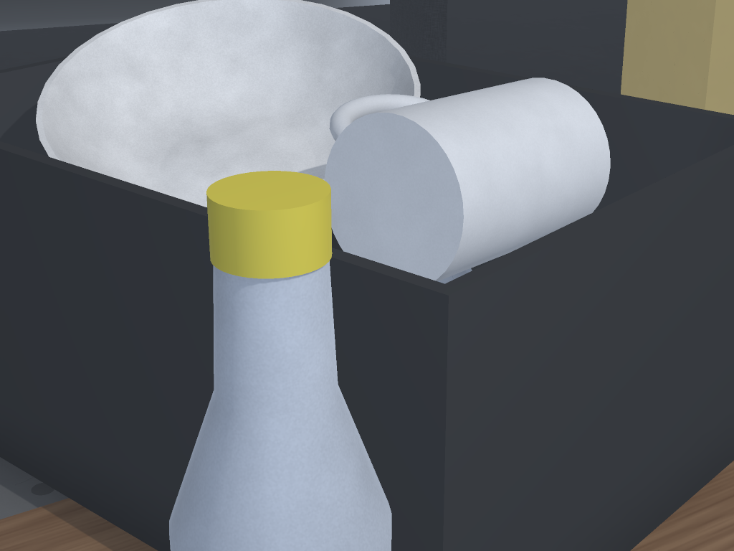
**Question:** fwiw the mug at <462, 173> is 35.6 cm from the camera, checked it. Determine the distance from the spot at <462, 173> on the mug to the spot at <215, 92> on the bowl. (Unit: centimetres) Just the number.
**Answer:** 18

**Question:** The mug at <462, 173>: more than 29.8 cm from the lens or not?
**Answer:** yes

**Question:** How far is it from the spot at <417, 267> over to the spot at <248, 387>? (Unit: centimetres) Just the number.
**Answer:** 15.3

